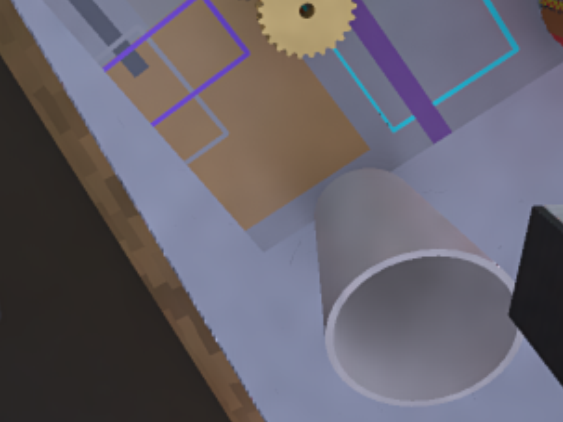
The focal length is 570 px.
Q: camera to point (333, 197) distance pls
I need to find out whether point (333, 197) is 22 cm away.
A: 28.9 cm
